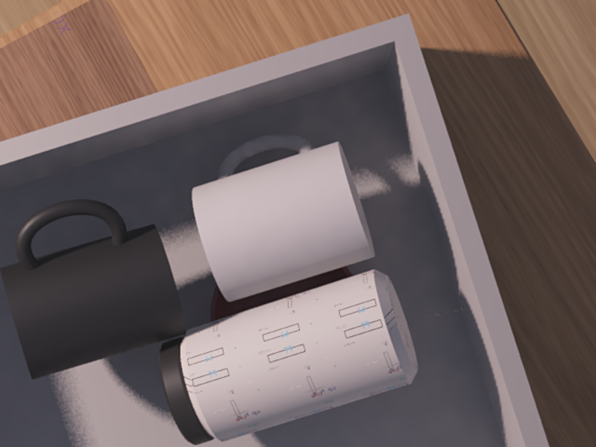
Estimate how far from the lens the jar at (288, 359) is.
96.6 cm
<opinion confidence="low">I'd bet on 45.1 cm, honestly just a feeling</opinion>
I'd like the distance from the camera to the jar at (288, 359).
96.6 cm
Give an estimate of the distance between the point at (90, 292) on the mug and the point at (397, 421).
24.2 cm
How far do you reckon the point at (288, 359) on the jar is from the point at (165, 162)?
19.1 cm
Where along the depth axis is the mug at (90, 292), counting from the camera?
96.5 cm
